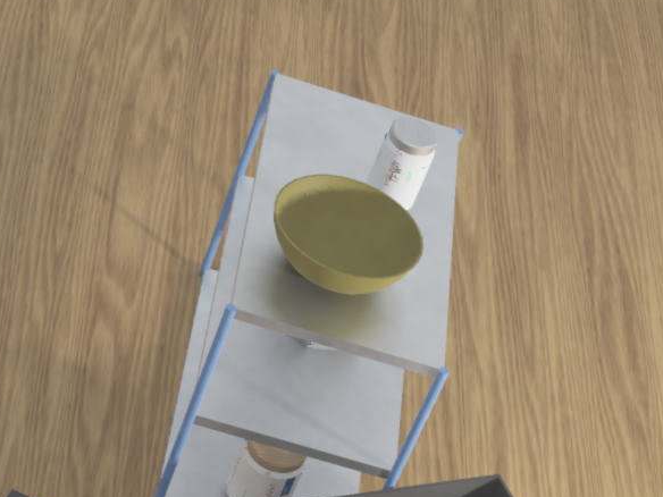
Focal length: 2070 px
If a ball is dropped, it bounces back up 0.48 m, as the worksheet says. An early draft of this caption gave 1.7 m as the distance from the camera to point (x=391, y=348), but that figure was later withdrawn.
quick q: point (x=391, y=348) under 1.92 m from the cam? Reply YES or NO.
NO.
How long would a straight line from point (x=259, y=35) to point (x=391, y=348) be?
1.17 m.
